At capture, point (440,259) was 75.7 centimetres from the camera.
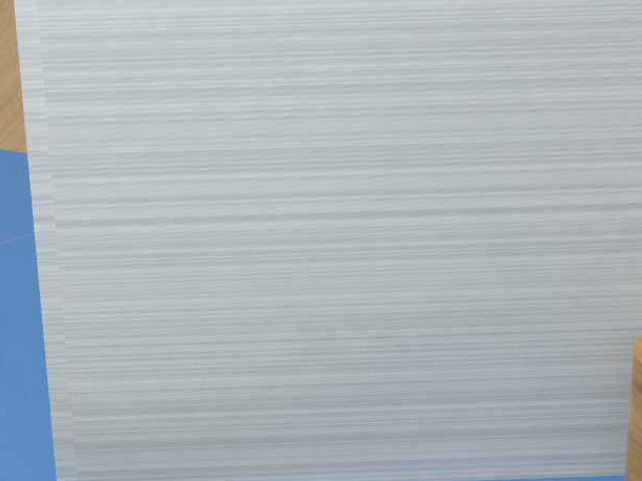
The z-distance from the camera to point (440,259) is 75.7 centimetres.
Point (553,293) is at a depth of 76.5 centimetres.
